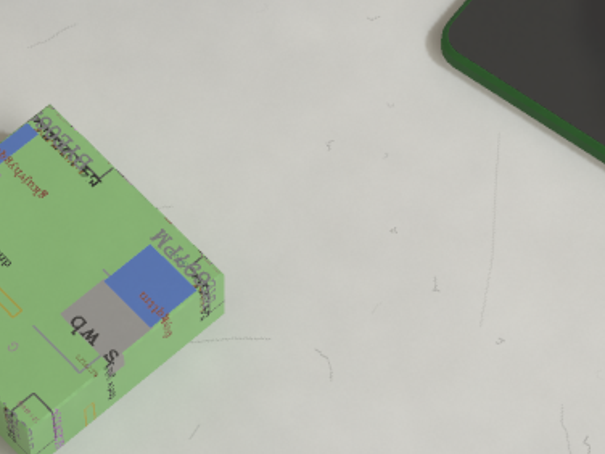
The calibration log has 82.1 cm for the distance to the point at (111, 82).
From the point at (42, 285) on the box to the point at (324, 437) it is 8 cm.
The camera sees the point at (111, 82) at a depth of 82.1 cm.
